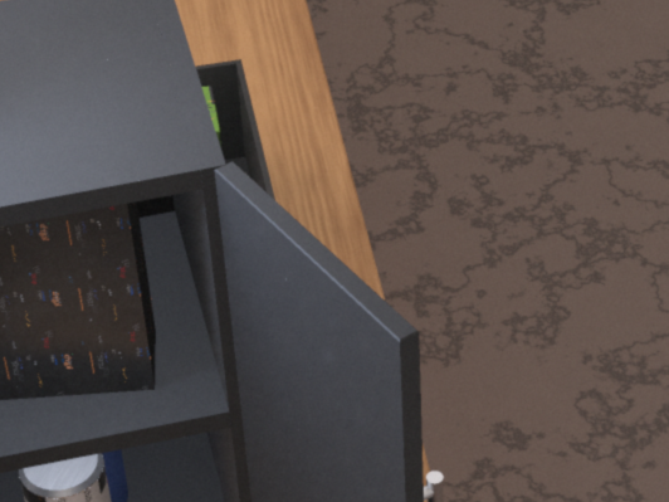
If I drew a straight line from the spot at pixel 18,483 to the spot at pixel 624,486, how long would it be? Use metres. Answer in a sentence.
It comes to 1.08m.
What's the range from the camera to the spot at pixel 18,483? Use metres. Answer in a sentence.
The spot at pixel 18,483 sits about 1.7m away.
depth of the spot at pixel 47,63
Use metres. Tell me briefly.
1.38m from the camera.
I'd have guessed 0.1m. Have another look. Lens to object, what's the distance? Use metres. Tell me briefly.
Close to 1.38m.
